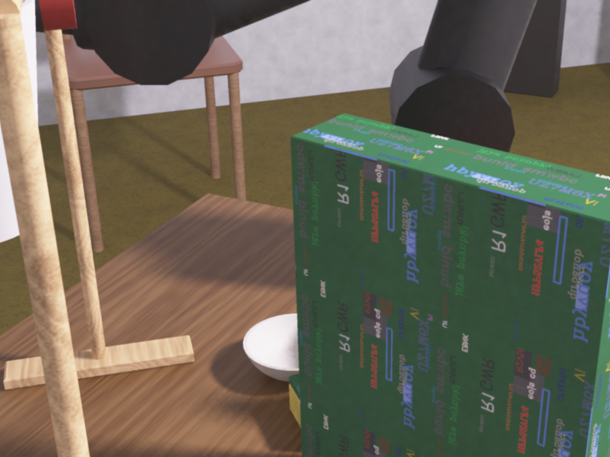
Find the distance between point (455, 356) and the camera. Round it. Close to 21 in.
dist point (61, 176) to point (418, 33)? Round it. 57 in or so.
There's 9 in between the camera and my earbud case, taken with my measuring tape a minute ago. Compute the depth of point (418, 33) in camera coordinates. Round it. 141 in, roughly.
